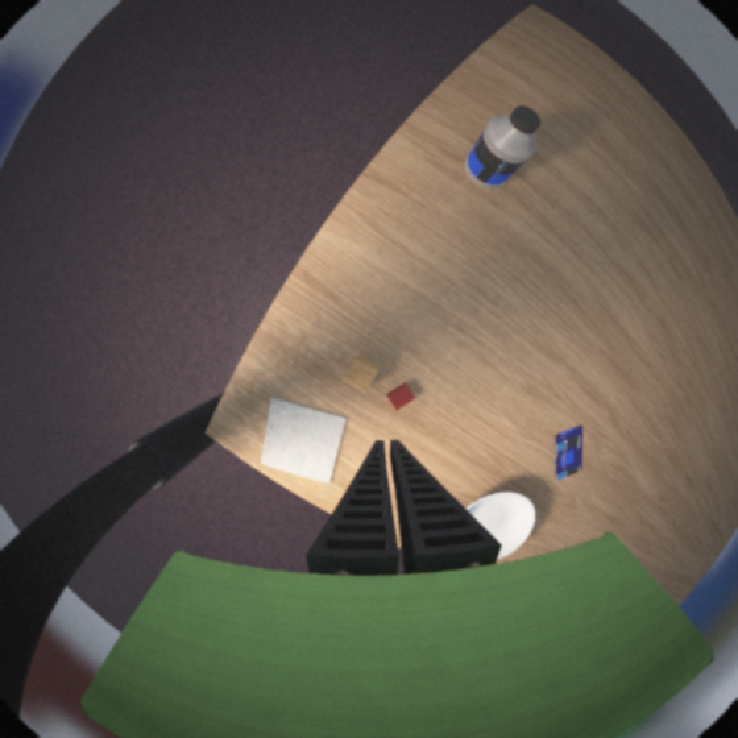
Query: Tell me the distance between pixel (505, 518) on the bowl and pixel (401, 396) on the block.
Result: Around 0.273 meters.
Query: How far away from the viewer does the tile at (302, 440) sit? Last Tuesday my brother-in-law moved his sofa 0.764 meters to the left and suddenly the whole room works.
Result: Around 0.397 meters.
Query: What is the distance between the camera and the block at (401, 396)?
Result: Around 0.377 meters.
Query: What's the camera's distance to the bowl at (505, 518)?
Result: Around 0.415 meters.
